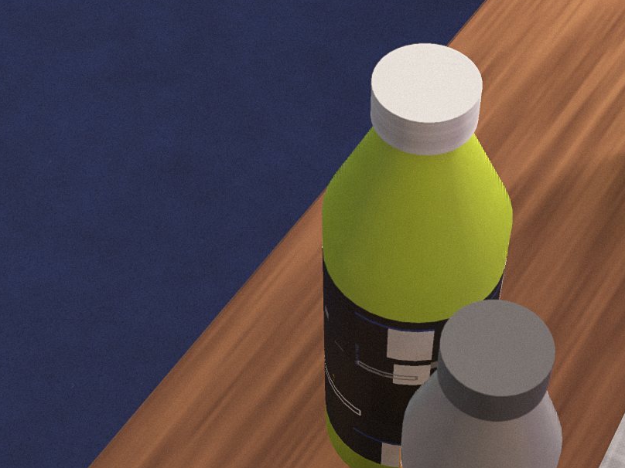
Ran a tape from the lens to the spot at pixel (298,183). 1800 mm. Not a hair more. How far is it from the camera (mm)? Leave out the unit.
1800

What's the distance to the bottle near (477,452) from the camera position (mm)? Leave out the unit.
421

